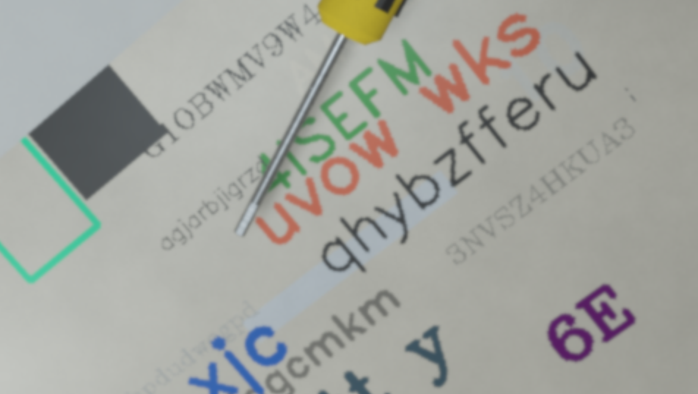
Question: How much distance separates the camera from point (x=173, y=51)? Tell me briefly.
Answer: Looks like 265 mm.

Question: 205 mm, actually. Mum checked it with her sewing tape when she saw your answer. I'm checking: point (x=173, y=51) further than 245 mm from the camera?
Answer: No.

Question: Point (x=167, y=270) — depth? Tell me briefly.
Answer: 216 mm.

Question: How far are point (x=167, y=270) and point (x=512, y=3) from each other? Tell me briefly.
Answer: Straight line: 94 mm.

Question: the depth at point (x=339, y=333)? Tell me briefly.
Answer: 219 mm.

